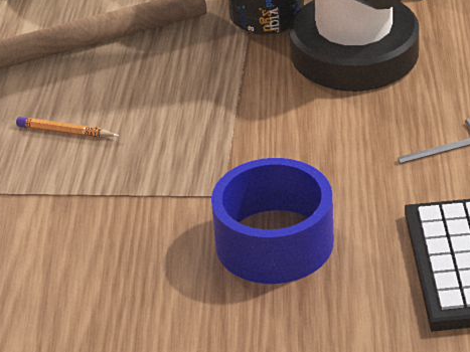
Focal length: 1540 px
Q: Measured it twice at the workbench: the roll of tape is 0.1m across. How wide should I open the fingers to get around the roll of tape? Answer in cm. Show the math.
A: True size ≈ 10.0 cm, as given
So the width is 10.0 cm.
